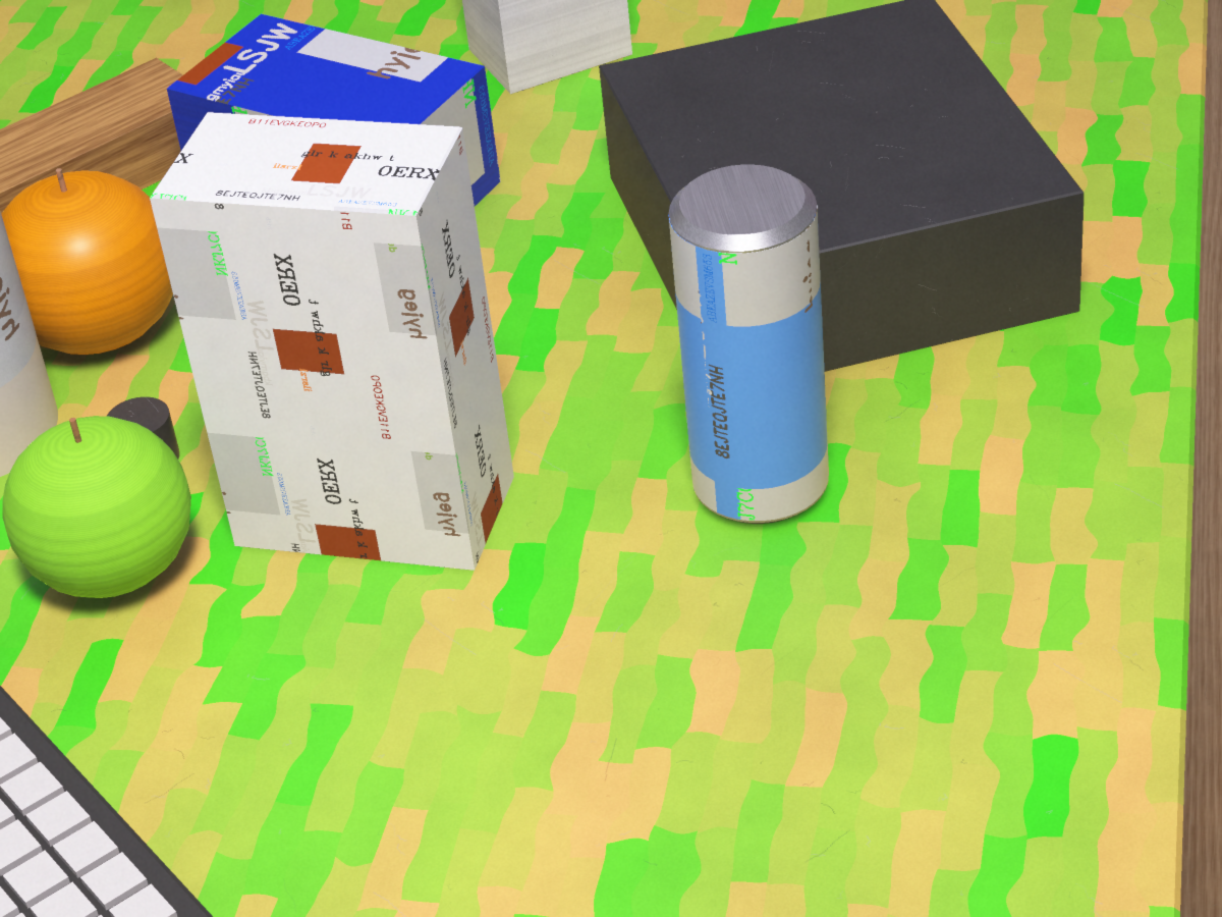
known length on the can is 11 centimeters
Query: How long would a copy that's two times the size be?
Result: 22 centimeters.
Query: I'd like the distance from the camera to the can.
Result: Around 71.4 centimeters.
